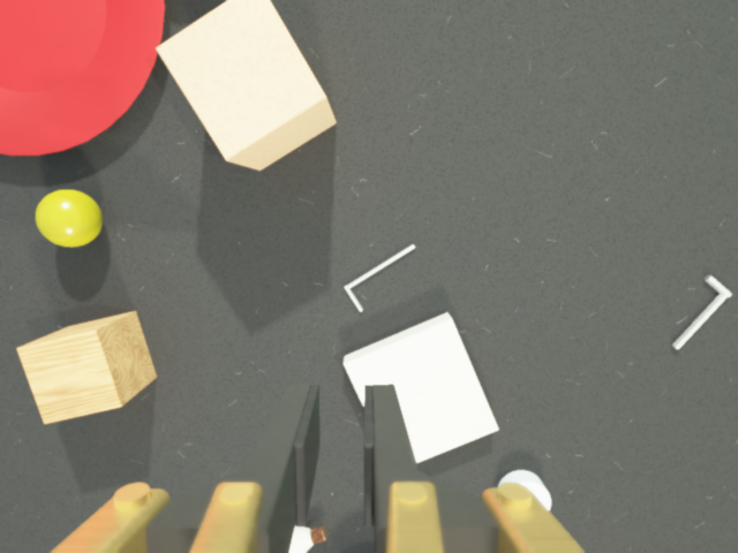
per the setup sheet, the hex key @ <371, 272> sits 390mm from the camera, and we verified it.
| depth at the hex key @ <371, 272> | 390mm. |
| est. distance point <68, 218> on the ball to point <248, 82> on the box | 177mm. |
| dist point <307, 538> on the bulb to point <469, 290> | 257mm. |
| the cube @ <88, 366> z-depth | 343mm. |
